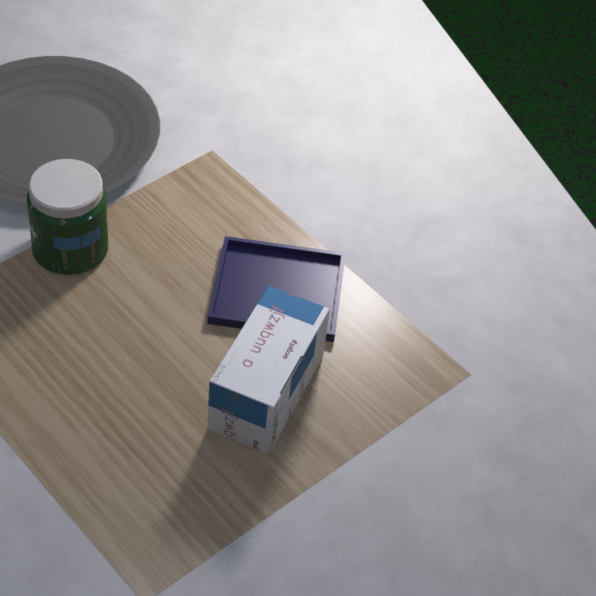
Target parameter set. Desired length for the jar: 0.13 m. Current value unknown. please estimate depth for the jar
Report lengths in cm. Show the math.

True size ~ 12.2 cm
Endpoints: (63, 159), (71, 274)
Size in pixels = sqrt((71 - 63)**2 + (274 - 159)**2) = 115 px
Focal length ~ 1330 px
Distance from the camera = focal length * true size / size in pixels = 1330 * 12.2 / 115 = 141.1 cm
